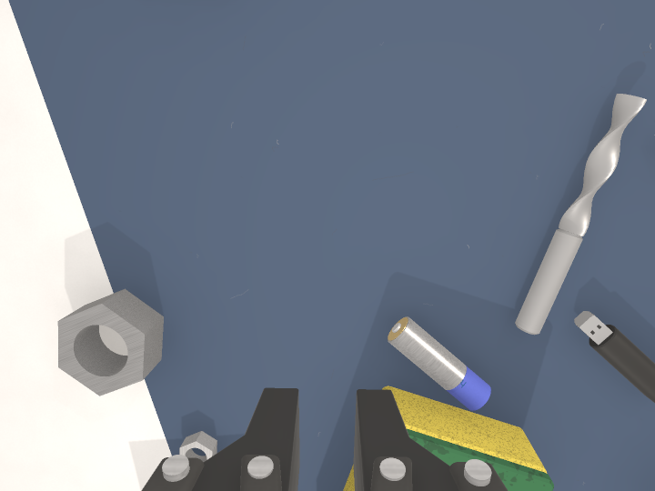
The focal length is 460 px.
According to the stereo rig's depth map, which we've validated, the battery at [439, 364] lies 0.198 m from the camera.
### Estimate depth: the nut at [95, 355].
~0.213 m

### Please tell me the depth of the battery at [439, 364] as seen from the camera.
0.198 m

